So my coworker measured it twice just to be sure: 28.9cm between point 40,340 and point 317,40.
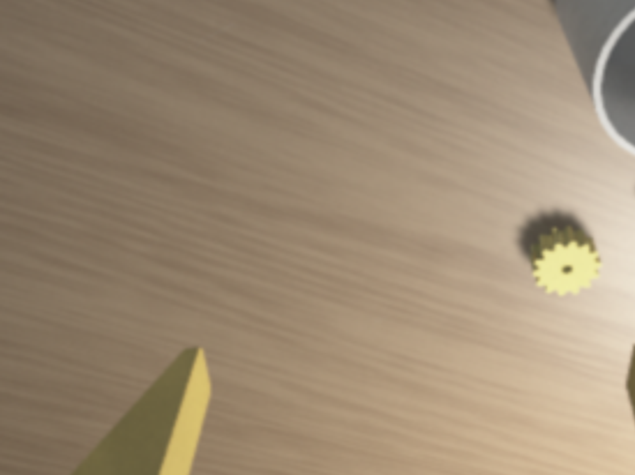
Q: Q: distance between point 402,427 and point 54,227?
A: 28cm.
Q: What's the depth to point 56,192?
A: 50.3cm.
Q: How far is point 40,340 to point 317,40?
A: 28.9cm.
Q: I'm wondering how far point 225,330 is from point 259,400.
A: 7cm.
